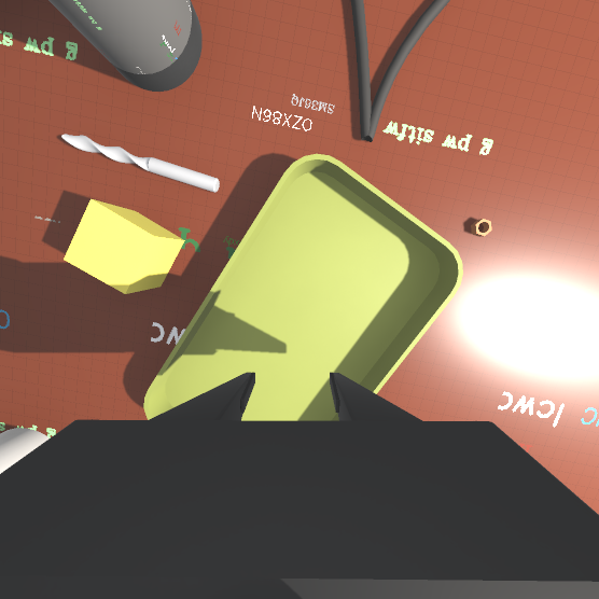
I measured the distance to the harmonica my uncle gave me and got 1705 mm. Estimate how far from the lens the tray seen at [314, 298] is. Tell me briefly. The depth is 172 mm.
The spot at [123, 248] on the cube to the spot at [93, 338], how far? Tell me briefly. Looks like 88 mm.
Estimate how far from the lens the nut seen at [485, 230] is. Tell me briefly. Looks like 165 mm.
